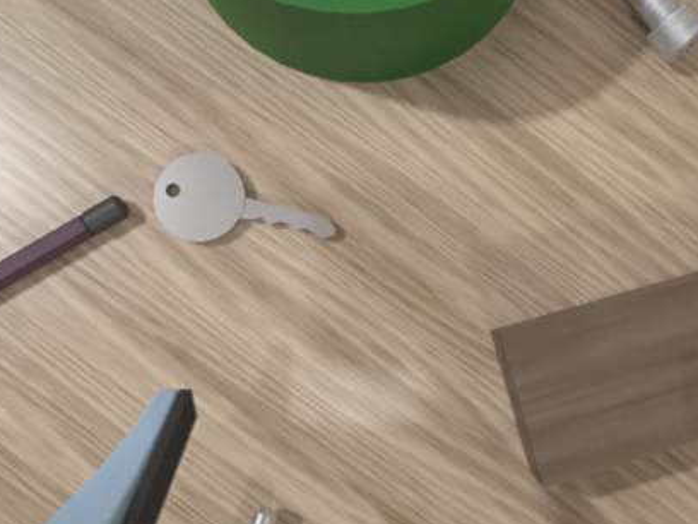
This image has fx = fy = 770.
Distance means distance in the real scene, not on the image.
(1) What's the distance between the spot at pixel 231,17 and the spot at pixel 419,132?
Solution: 59 millimetres
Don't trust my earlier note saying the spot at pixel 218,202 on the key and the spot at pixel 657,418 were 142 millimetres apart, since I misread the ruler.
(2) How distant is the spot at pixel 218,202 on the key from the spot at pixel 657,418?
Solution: 130 millimetres
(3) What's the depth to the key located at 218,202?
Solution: 218 millimetres
